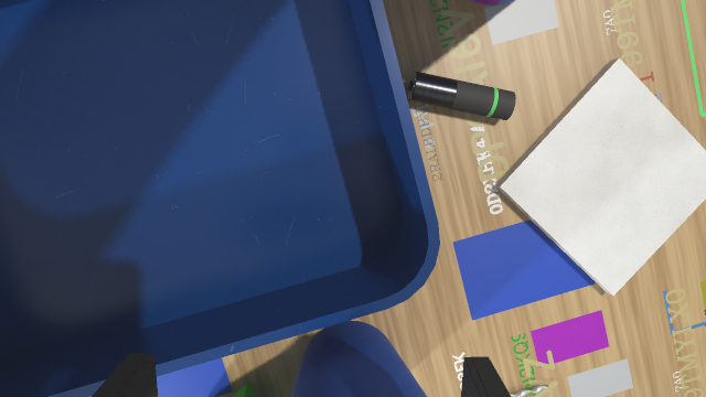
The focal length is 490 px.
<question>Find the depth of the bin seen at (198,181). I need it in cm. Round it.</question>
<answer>About 24 cm.</answer>
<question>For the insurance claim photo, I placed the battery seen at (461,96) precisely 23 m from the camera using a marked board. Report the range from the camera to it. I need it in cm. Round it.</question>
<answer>23 m can't be right. It looks like about 23 cm.</answer>
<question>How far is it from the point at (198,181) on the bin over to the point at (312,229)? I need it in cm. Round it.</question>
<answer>About 6 cm.</answer>
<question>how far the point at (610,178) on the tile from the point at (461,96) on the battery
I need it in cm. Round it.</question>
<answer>About 9 cm.</answer>
